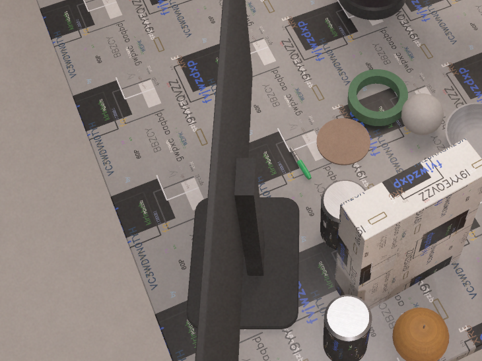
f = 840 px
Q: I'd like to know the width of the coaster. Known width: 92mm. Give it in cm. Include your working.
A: True span ≈ 9.2 cm (your figure)
No estimate is needed, so the answer is 9.2 cm.
